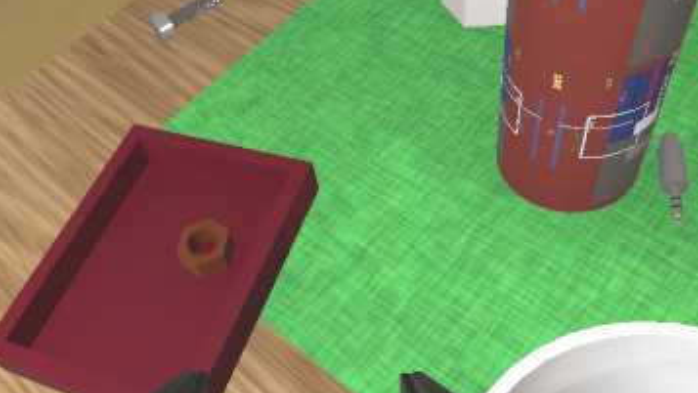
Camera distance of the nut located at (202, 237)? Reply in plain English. Roughly 276mm.
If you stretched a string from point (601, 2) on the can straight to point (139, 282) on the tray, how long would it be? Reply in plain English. approx 191mm
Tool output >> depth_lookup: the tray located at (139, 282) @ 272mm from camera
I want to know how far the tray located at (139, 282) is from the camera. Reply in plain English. 272mm.
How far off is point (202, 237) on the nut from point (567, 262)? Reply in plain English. It comes to 139mm.
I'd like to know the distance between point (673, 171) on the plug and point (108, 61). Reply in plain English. It comes to 269mm.
